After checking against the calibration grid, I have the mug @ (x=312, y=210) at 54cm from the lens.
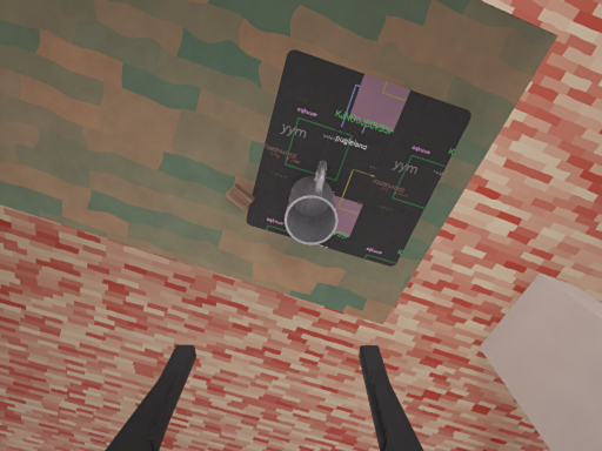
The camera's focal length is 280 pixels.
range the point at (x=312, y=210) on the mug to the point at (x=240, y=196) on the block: 13.6cm
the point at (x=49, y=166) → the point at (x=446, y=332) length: 185.2cm
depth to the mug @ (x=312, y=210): 54cm
